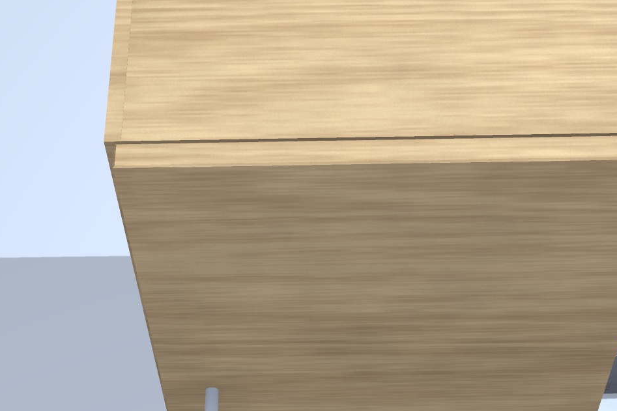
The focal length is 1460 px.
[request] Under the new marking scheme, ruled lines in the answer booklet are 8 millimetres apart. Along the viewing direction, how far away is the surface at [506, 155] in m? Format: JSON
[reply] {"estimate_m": 0.686}
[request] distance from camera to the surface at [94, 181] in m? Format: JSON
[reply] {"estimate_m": 1.378}
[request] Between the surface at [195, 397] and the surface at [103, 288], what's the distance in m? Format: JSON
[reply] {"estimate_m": 0.44}
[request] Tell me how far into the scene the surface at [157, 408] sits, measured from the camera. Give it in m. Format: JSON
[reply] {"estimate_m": 1.245}
